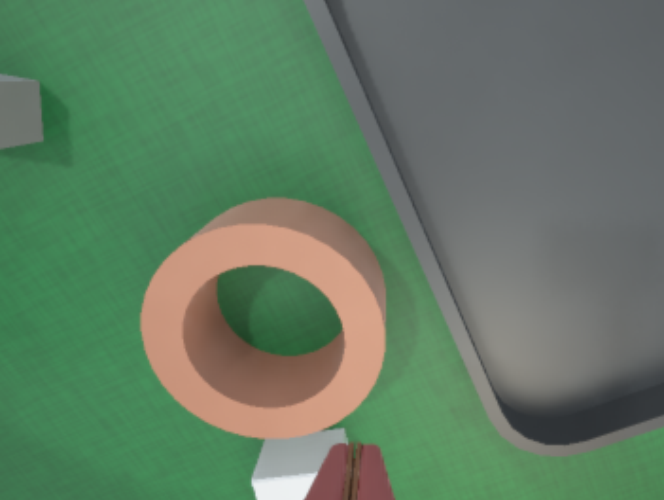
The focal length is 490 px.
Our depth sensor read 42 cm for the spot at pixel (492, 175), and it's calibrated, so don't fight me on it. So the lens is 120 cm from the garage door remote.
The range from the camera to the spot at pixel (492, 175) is 42 cm.
